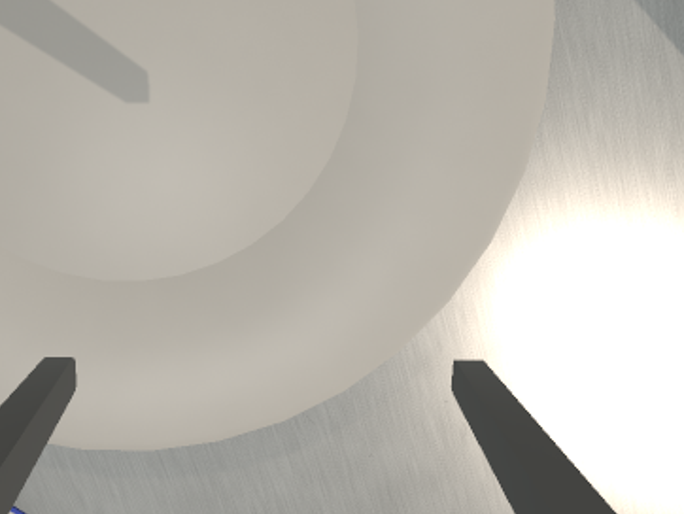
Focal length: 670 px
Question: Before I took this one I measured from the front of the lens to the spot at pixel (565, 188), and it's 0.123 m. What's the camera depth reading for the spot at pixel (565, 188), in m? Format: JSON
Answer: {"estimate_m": 0.123}

